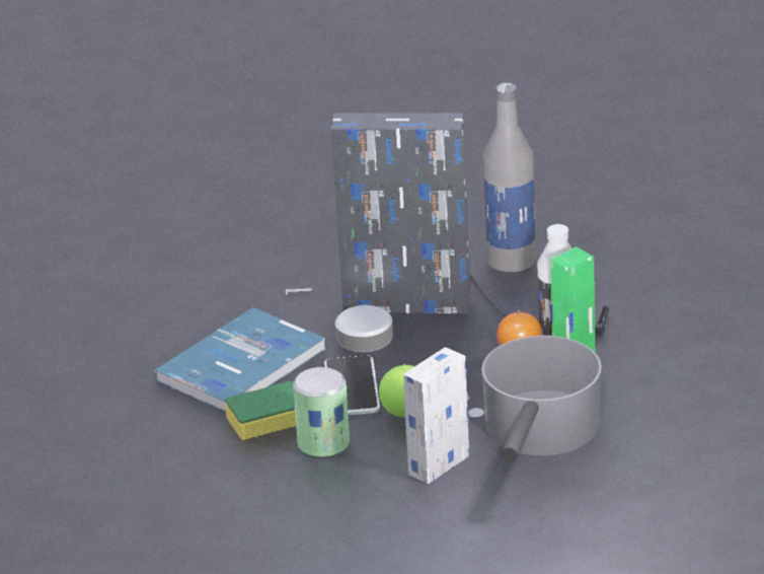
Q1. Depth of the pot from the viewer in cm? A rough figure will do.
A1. 464

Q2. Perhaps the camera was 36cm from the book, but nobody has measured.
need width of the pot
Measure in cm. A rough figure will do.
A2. 16

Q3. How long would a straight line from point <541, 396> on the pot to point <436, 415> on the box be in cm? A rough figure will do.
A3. 26

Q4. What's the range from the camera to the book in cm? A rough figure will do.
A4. 474

